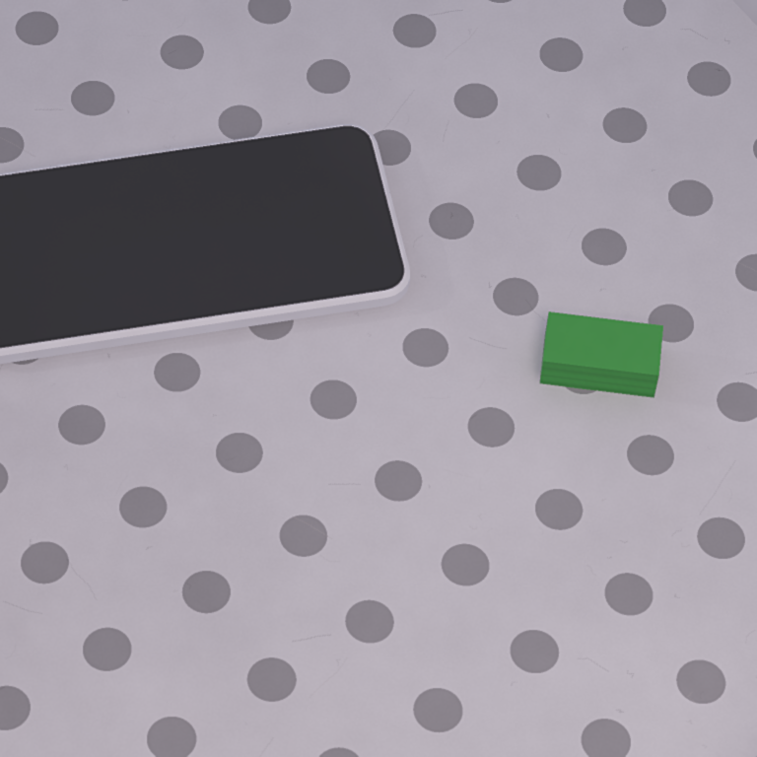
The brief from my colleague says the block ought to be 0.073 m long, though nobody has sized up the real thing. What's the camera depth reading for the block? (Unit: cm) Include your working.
Real size ≈ 3.9 cm
Edge pixels: (543, 347), (659, 361)
Size in pixels = √((659 - 543)² + (361 - 347)²) = 117 px
Focal length ≈ 3200 px
Depth = focal length × real size / size in pixels = 3200 × 3.9 / 117 = 106.7 cm
